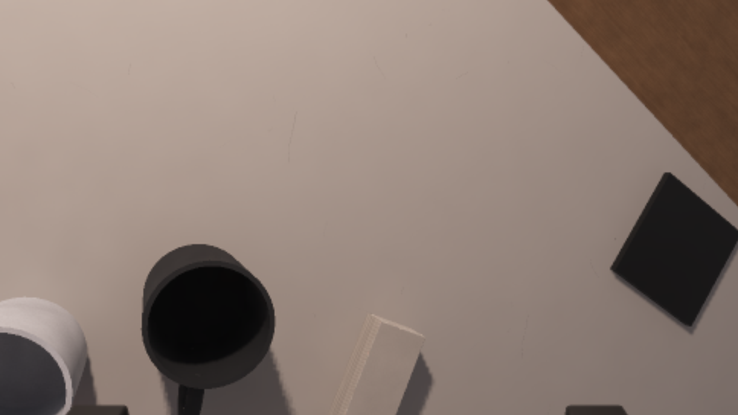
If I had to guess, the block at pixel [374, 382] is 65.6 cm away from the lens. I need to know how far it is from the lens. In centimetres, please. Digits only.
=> 49.6
